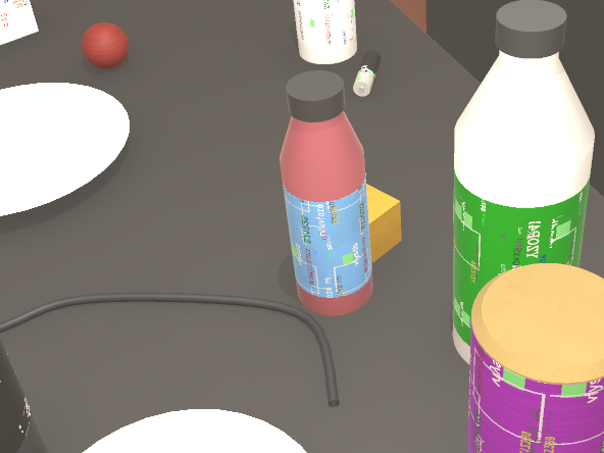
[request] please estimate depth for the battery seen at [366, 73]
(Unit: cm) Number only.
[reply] 72.7
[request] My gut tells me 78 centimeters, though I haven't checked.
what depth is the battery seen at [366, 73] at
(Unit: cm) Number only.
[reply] 72.7
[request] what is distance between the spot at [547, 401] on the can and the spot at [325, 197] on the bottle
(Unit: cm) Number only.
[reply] 18
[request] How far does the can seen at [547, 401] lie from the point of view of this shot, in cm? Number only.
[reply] 35
